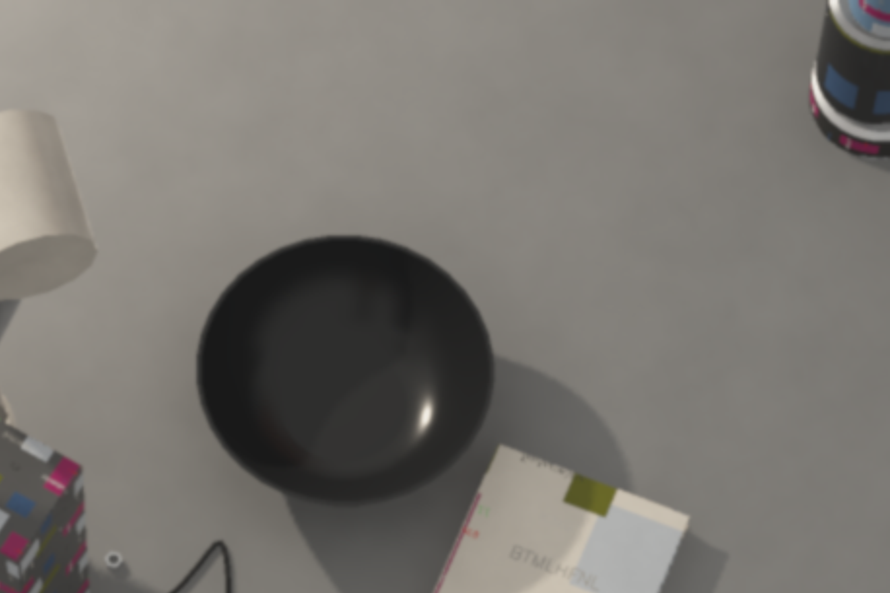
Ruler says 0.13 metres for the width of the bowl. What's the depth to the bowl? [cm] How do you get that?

True size: about 13.0 cm (your figure)
Endpoints: (197, 370), (492, 370)
Size in the image = 492 - 197 = 295 px
Focal length: about 6220 px
Distance from the camera = focal length * true size / size in the image = 6220 * 13.0 / 295 = 274.1 cm
